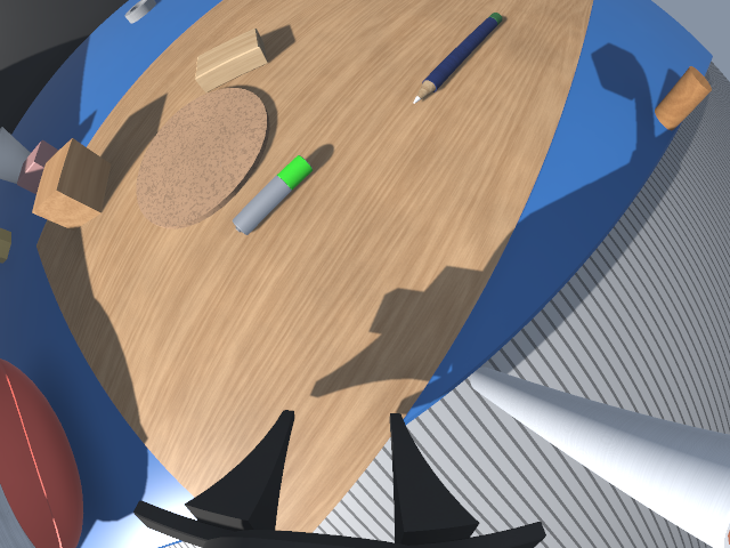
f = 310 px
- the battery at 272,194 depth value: 13 cm.
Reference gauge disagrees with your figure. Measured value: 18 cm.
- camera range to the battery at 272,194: 18 cm.
